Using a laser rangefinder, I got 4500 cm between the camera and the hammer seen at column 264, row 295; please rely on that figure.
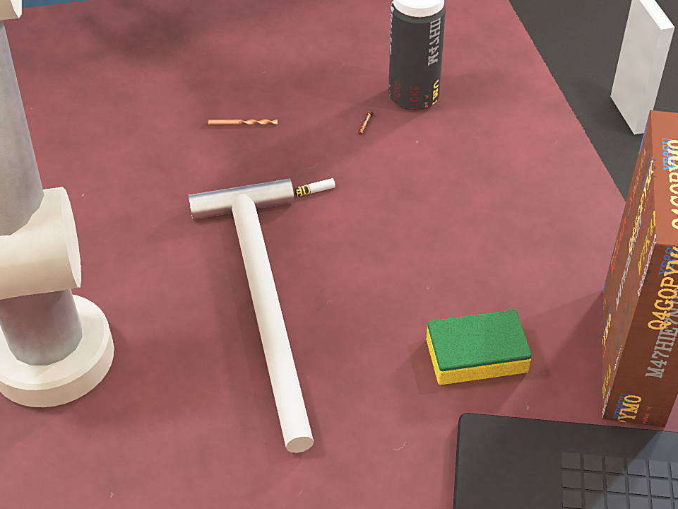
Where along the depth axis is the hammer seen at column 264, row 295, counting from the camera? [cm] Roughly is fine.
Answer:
About 104 cm, going by the photo. Is 4500 cm a typo?
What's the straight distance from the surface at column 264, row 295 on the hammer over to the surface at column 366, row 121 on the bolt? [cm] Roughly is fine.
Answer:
30 cm
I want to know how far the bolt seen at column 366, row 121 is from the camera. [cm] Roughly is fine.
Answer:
125 cm
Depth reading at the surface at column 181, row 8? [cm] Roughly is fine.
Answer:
142 cm
